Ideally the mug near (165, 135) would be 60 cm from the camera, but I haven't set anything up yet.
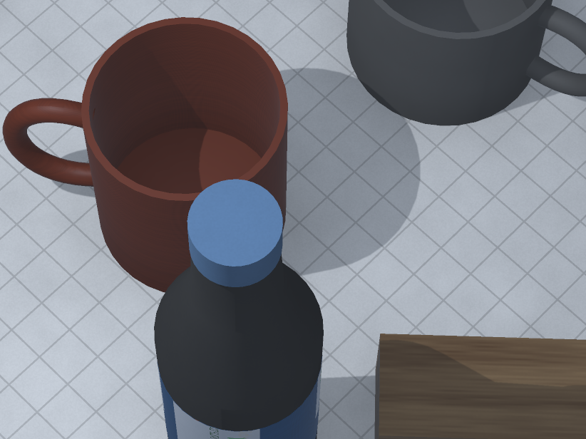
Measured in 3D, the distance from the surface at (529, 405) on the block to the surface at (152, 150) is 21 cm.
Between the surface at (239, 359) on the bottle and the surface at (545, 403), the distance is 17 cm.
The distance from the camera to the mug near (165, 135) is 93 cm.
